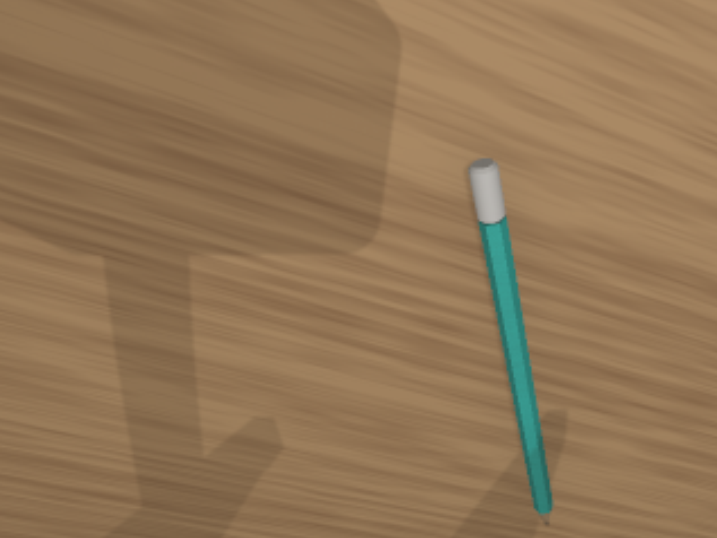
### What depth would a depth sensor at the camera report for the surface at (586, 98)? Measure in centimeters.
It's 15.2 centimeters away.

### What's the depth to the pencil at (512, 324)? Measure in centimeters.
About 18.2 centimeters.

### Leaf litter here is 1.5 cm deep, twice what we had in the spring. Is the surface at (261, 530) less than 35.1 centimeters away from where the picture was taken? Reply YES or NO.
YES

